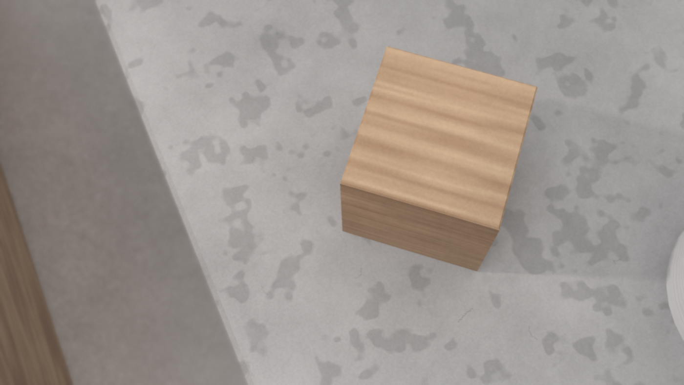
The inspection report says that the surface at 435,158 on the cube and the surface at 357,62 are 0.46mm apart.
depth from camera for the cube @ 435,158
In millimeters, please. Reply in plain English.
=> Approximately 240mm.
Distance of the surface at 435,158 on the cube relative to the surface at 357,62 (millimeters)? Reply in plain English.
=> 0.46mm can't be right. It looks like about 77mm.
